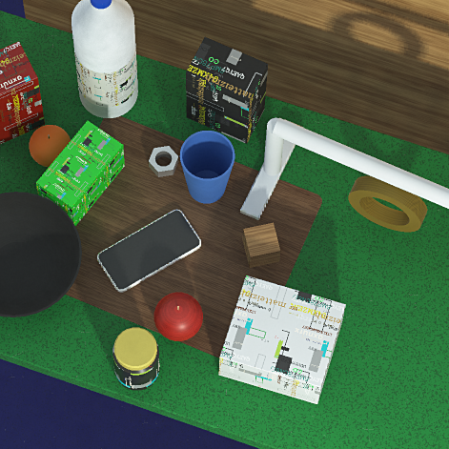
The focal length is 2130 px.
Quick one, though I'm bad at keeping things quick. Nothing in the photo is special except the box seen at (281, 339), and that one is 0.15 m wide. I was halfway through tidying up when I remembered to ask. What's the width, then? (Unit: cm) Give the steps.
Real size = 15.0 cm (from the question)
There's nothing to calculate: the width is 15.0 cm.
